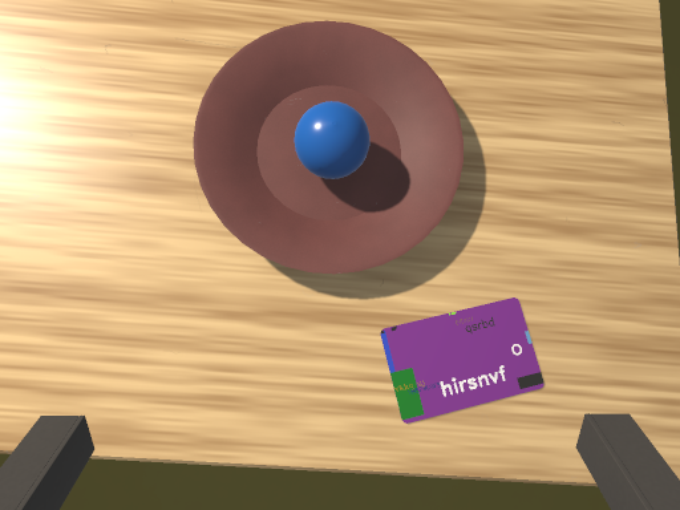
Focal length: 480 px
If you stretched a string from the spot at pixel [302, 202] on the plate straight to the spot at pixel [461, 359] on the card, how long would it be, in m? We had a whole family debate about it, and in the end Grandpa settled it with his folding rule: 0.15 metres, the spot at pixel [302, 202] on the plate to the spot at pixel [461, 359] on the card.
0.15
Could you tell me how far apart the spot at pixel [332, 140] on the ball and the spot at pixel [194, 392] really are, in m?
0.18
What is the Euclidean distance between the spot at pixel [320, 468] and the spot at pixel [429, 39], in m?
0.315
